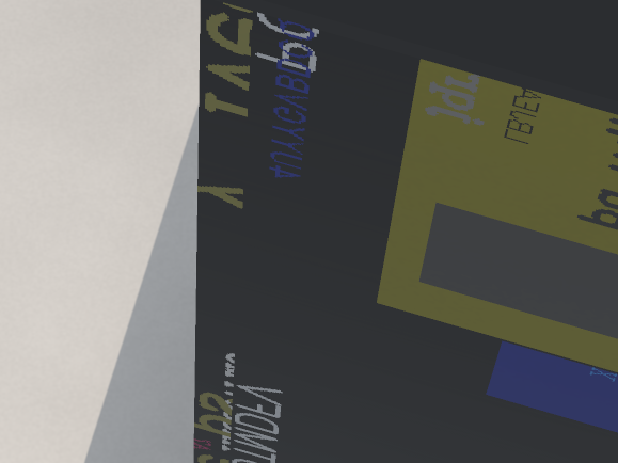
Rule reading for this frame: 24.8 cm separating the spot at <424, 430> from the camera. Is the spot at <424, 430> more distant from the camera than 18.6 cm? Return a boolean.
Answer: true
